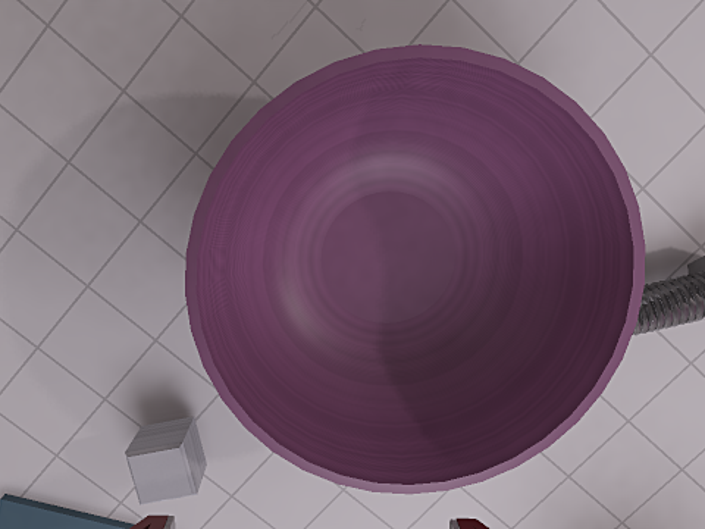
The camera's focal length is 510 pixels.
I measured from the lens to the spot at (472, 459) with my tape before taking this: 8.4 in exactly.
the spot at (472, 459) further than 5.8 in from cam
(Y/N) Y
